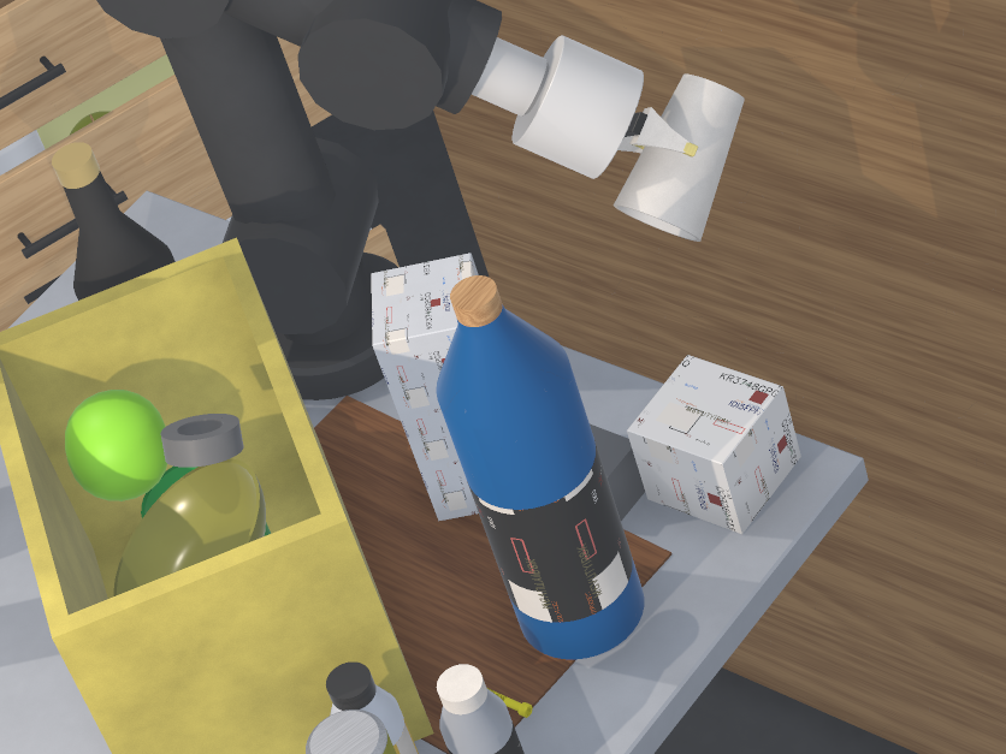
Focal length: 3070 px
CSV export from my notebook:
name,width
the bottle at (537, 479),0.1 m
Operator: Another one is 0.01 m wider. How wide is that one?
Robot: It works out to 0.11 m.
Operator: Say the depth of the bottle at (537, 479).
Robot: It's 2.27 m away.
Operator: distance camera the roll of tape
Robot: That's 2.38 m.
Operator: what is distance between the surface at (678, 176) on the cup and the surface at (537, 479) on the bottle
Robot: Straight line: 0.32 m.
